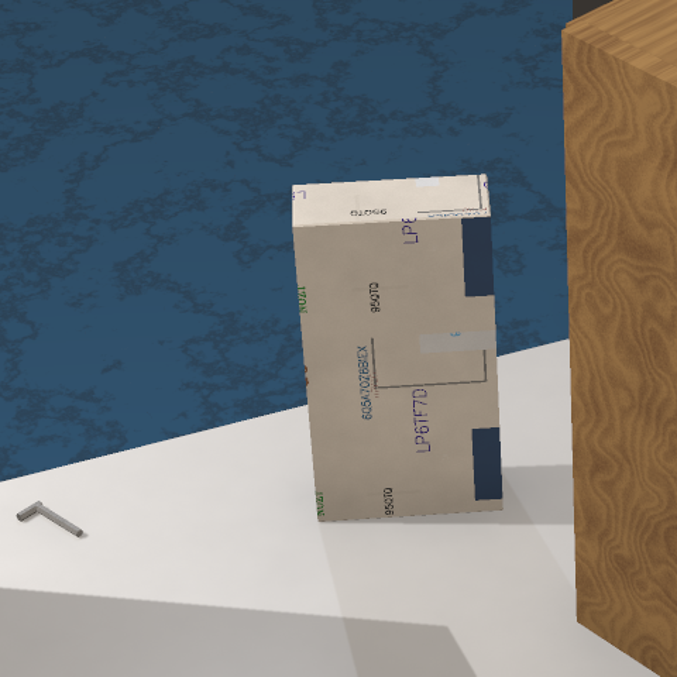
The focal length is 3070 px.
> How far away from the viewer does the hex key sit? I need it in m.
I'd say 1.58 m.
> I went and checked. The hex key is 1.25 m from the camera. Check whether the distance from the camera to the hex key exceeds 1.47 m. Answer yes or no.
No.
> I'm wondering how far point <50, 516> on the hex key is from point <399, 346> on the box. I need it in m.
0.17 m
